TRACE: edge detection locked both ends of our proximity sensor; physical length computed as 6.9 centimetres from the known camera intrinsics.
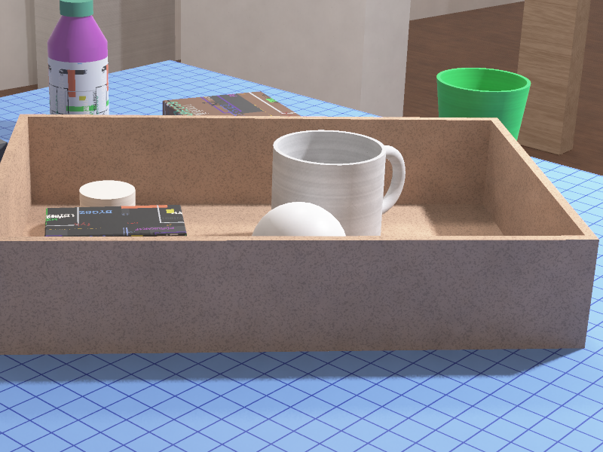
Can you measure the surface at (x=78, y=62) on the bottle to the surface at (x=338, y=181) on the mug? ~36 centimetres
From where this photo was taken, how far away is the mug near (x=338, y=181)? ~86.1 centimetres
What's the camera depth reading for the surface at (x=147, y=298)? ~75.1 centimetres
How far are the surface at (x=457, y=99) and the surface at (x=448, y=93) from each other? ~1.1 centimetres
